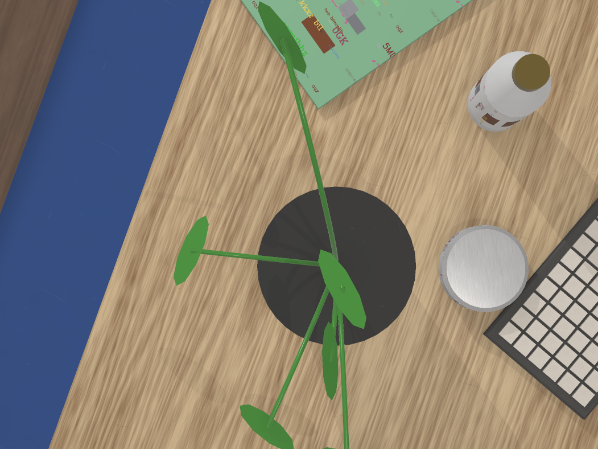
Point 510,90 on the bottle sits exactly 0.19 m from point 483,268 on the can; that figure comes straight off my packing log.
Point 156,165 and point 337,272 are 0.395 m apart.
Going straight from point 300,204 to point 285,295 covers 0.08 m.
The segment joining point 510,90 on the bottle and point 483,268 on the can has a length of 0.19 m.
